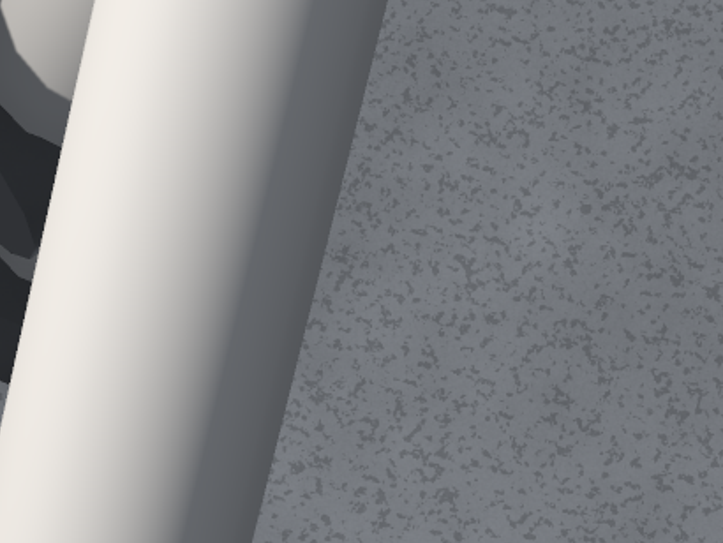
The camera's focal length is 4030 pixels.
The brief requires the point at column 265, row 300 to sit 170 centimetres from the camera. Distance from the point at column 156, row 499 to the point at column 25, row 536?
2.2 centimetres
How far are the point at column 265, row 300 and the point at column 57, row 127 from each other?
27.1 centimetres
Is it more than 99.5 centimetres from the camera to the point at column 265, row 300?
nope
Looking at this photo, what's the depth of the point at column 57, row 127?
85.4 centimetres
